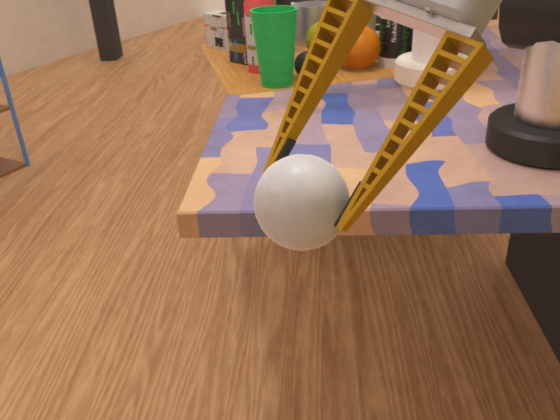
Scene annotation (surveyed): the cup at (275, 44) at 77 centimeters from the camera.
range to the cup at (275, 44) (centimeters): 77
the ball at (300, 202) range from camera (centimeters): 28
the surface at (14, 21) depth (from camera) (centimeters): 341
